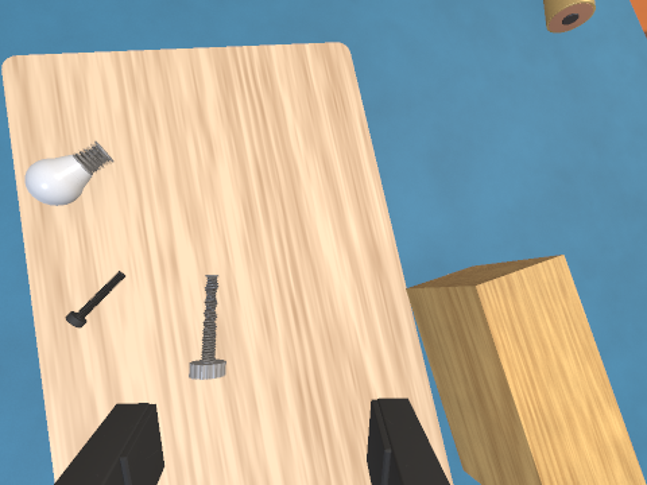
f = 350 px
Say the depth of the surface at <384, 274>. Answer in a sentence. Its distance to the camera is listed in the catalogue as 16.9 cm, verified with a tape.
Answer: The depth is 16.9 cm.
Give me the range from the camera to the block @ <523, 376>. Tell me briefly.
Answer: 11.8 cm.
